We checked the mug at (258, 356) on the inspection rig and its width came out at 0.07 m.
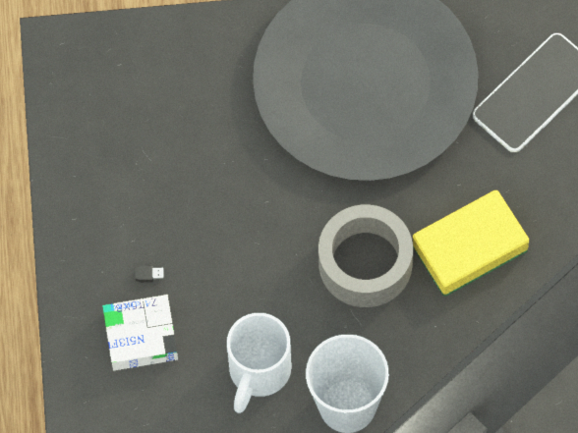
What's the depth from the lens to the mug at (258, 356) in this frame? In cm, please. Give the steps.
True size ≈ 7.0 cm (as stated)
Opposite edges: (229, 364), (290, 359)
Size in pixels = sqrt((290 - 229)^2 + (364 - 359)^2) = 61 px
Focal length ≈ 3760 px
Distance from the camera = focal length * true size / size in pixels = 3760 * 7.0 / 61 = 431.5 cm
